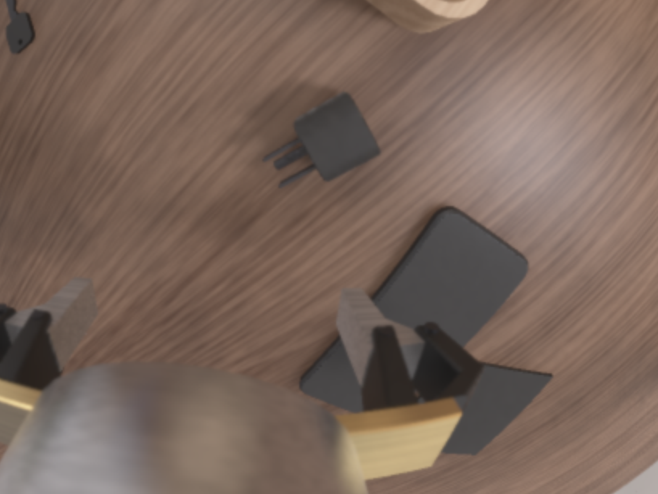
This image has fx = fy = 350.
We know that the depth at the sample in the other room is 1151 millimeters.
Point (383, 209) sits 174 millimeters from the camera.
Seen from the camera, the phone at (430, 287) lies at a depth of 184 millimeters.
